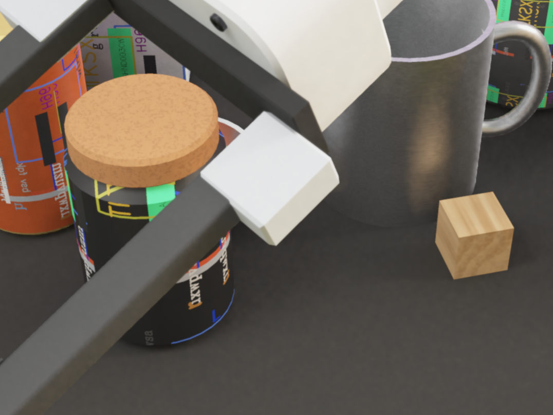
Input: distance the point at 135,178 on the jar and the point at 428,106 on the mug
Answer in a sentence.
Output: I get 15.7 centimetres.
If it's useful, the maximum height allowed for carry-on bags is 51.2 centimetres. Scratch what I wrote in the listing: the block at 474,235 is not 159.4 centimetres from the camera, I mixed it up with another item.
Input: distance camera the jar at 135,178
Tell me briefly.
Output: Depth: 46.9 centimetres.
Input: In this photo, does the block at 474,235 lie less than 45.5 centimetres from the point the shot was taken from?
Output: no
